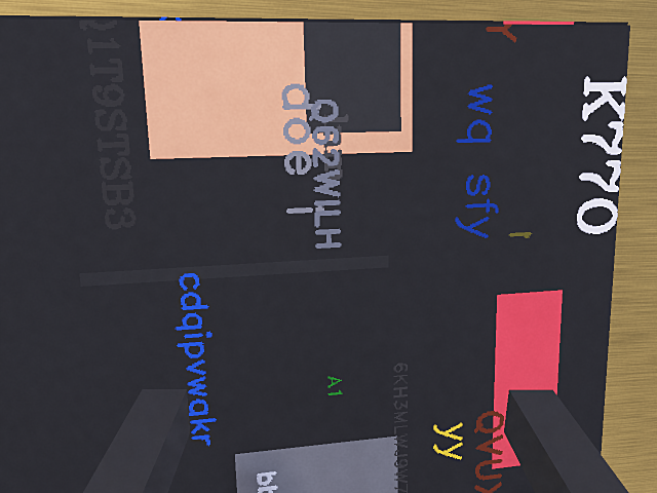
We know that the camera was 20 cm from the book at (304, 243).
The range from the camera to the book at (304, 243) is 20 cm.
